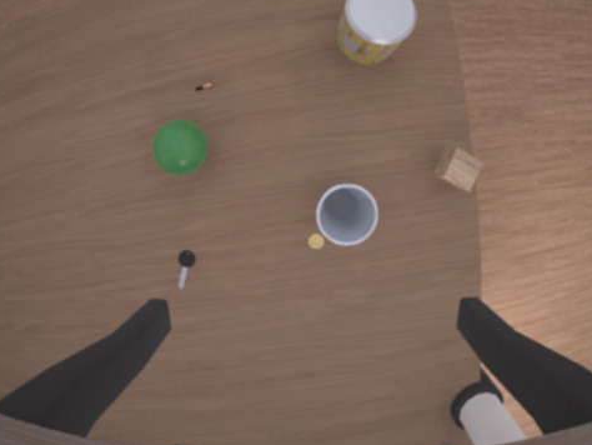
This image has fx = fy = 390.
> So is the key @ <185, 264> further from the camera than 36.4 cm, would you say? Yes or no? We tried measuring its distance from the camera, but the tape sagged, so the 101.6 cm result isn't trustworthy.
Yes.
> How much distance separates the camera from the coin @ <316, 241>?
Roughly 50.3 cm.
